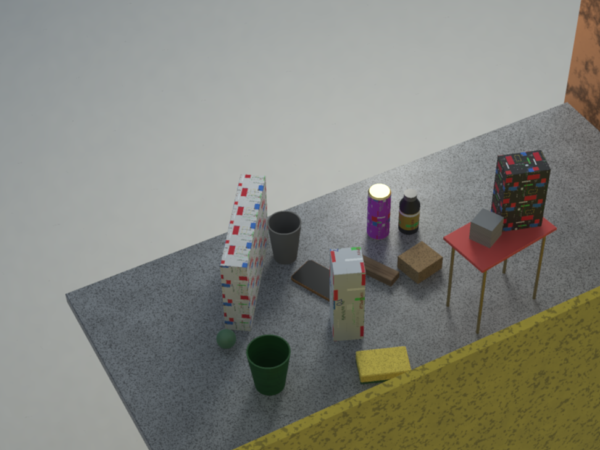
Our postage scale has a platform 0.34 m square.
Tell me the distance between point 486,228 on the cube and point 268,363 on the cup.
0.53 m.
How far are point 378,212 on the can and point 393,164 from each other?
1.59 m.
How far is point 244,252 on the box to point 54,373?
1.38 m.
